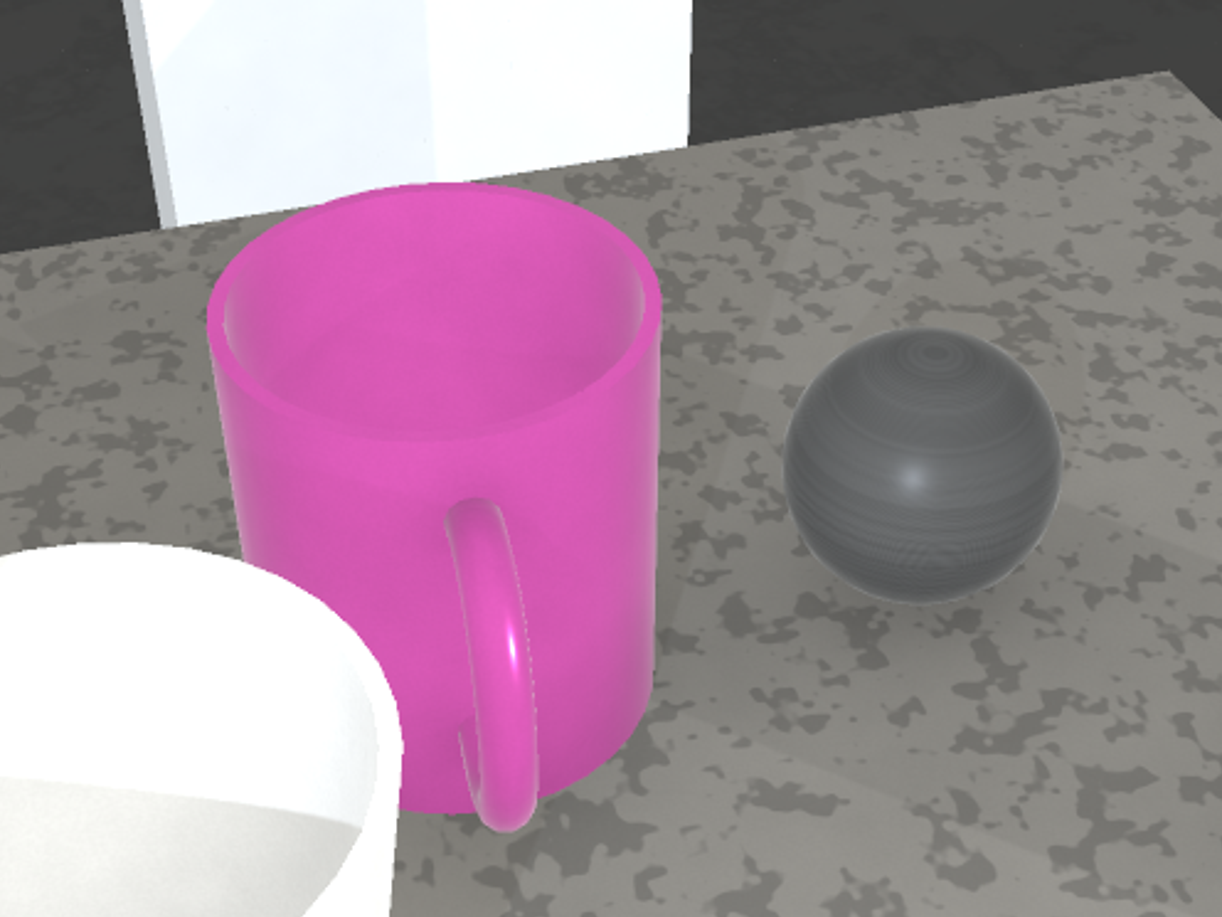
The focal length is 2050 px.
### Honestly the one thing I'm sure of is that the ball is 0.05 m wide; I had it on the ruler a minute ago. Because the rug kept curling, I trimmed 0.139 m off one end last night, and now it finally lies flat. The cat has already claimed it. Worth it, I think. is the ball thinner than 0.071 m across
Yes

